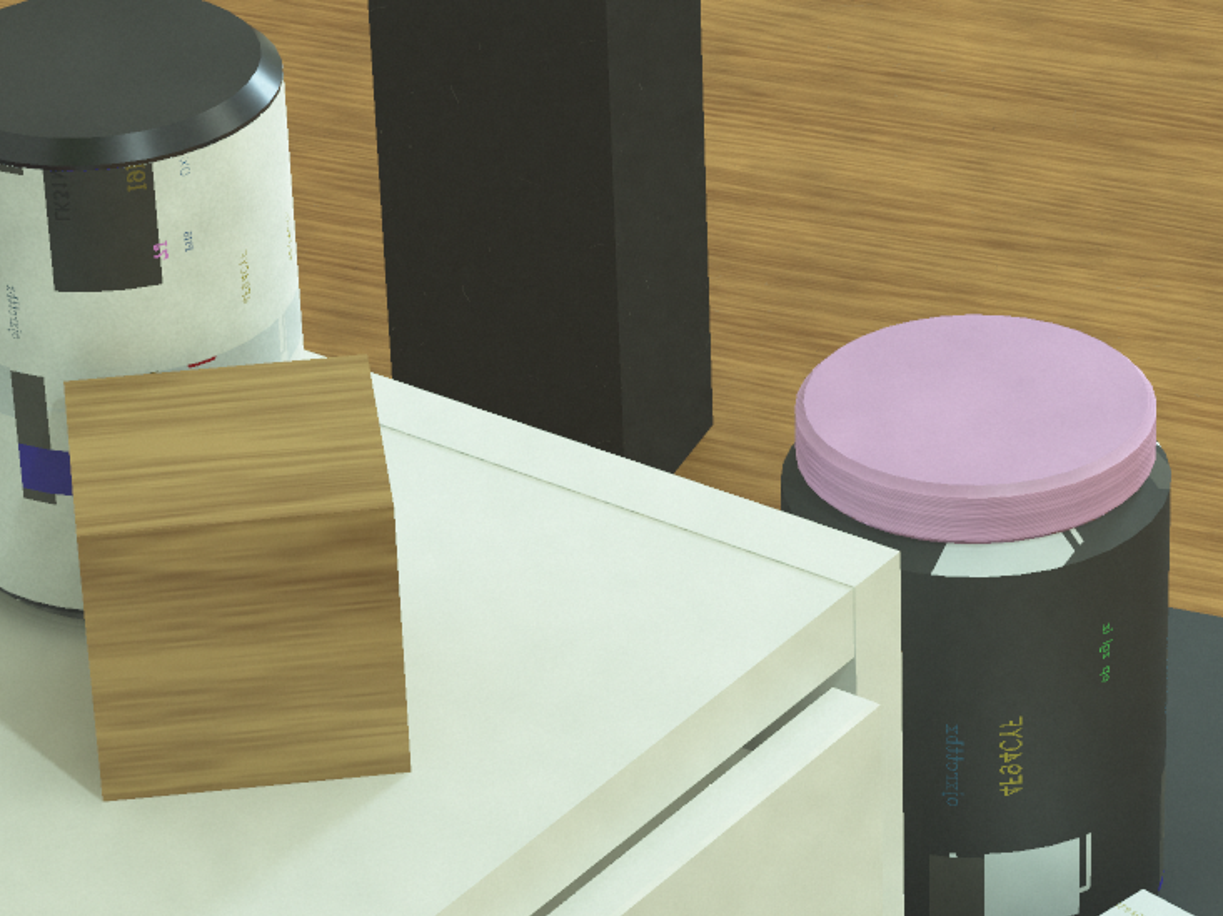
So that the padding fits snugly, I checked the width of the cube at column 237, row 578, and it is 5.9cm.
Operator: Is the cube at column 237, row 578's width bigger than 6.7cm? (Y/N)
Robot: N
